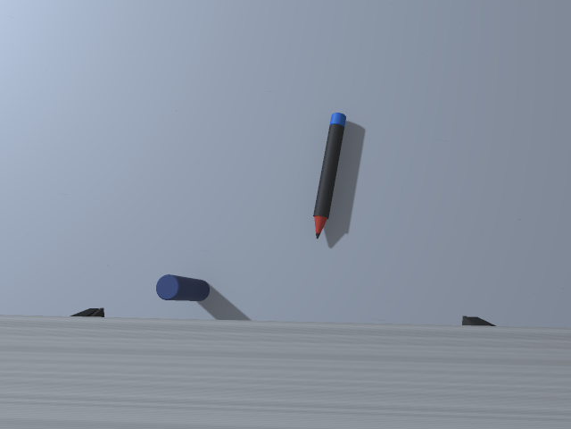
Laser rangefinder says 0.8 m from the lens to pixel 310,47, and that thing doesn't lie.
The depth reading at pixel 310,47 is 0.8 m.
